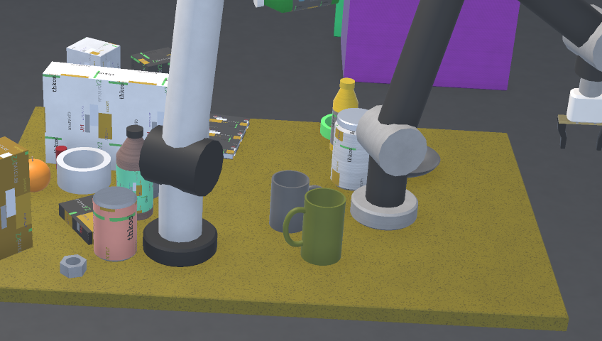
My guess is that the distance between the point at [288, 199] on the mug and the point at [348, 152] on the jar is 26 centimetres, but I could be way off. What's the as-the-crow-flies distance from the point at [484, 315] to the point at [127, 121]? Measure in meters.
0.78 m
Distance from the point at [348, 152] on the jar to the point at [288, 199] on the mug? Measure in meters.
0.2 m
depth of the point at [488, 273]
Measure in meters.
2.14 m
